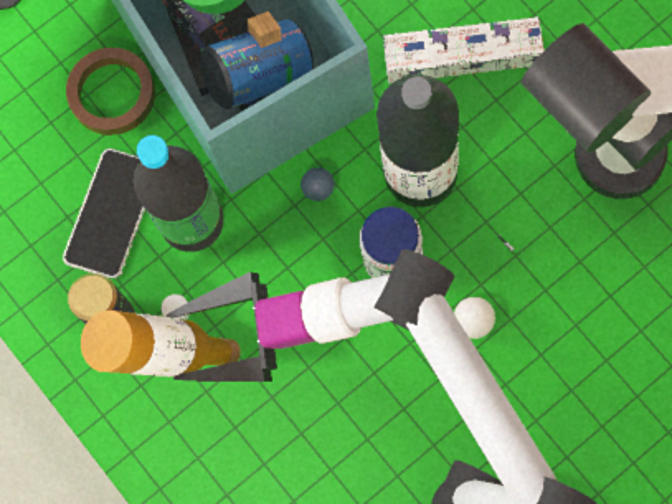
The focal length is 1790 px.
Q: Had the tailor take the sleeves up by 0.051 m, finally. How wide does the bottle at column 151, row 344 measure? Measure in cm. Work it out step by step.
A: Distance ≈ 179.9 cm
Endpoints: (158, 373), (163, 317)
Apparent size = √((163 − 158)² + (373 − 317)²) = 56 px
Real size = distance × apparent size ÷ focal length = 179.9 × 56 ÷ 1790 = 5.6 cm
